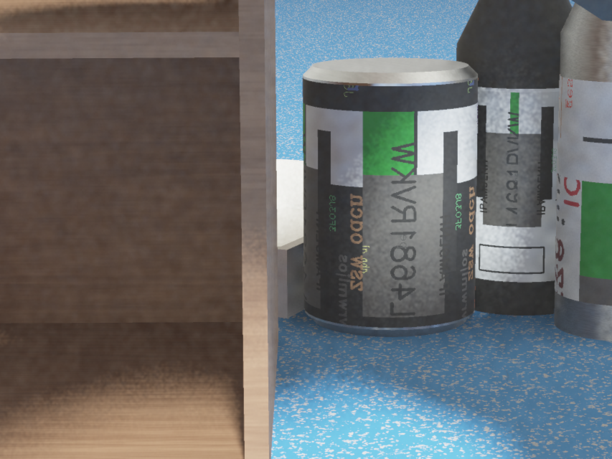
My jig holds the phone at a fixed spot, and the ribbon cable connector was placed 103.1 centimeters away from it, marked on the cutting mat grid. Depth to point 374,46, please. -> 208.8 centimeters
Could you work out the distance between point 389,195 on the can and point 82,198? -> 12.5 centimeters
